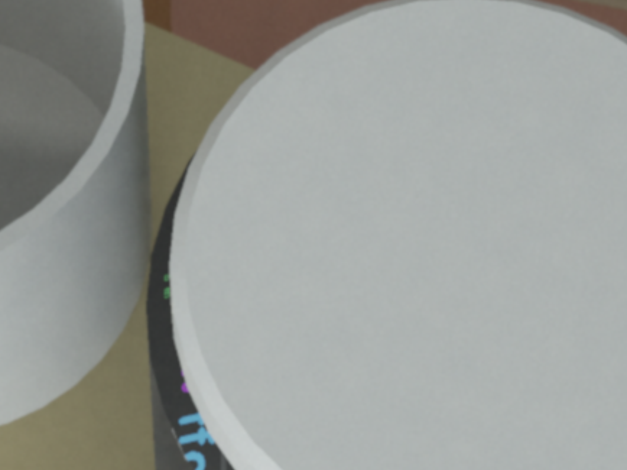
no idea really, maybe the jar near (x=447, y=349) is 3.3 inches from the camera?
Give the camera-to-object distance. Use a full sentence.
The jar near (x=447, y=349) is at a depth of 11.3 inches.
